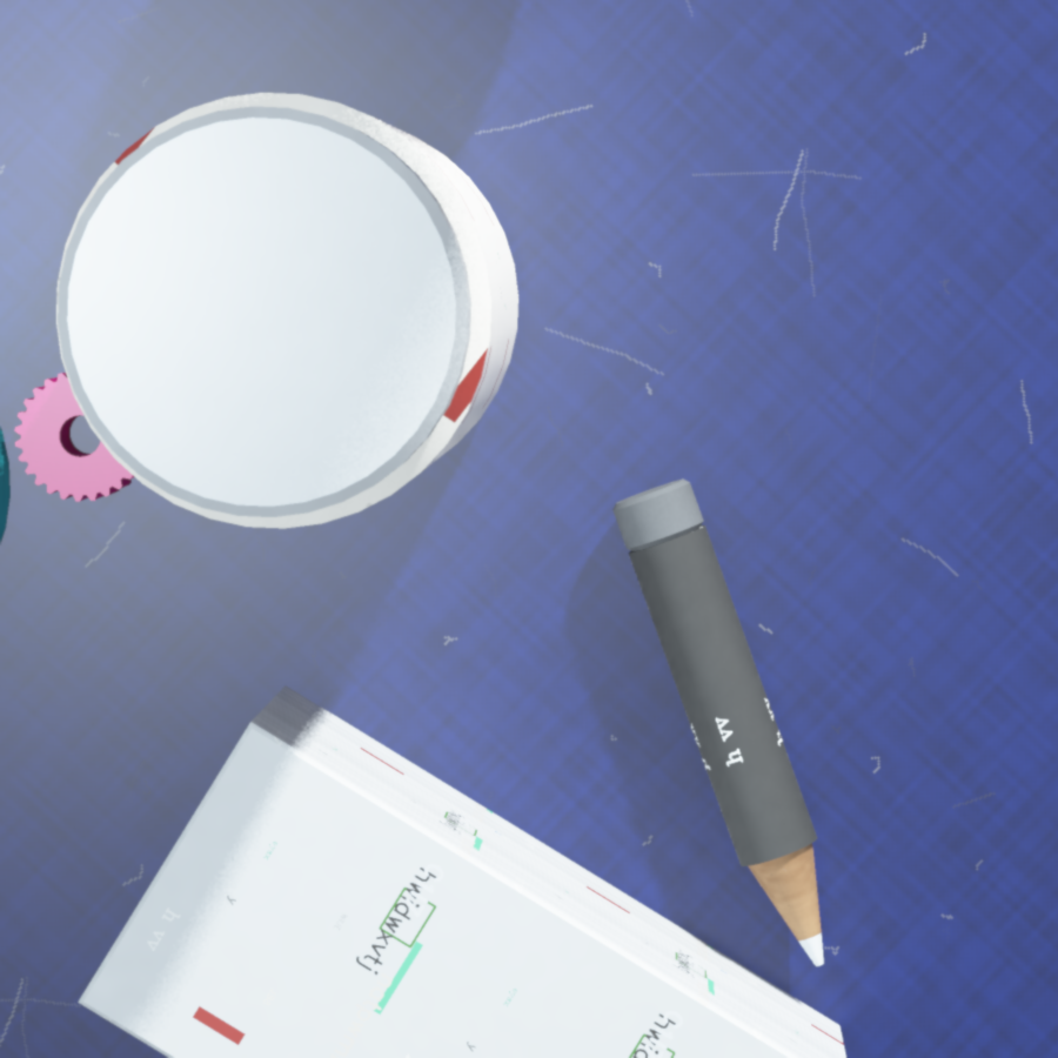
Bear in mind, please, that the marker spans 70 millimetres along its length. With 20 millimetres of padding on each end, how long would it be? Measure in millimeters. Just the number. 110
